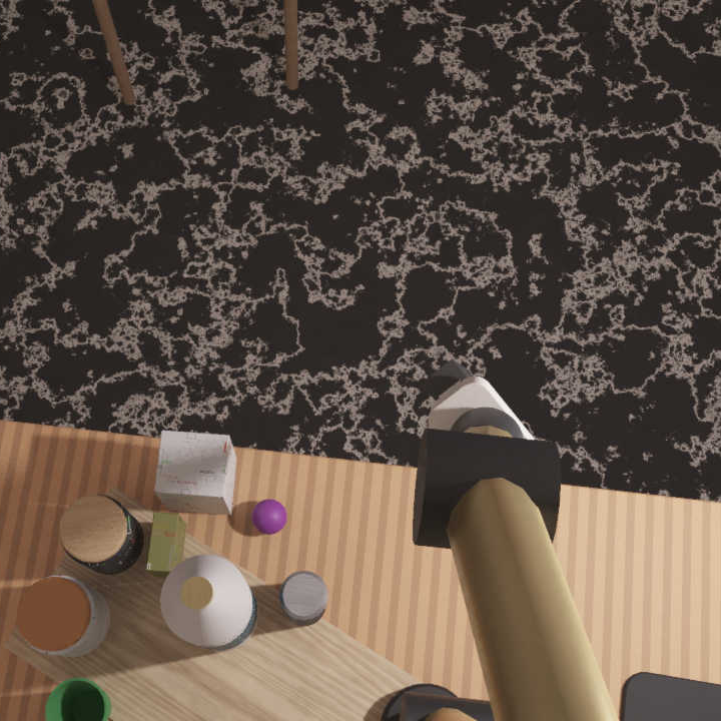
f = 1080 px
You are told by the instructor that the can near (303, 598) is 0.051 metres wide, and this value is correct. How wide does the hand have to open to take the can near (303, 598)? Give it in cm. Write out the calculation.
True span ~ 5.1 cm (given)
Answer: 5.1 cm
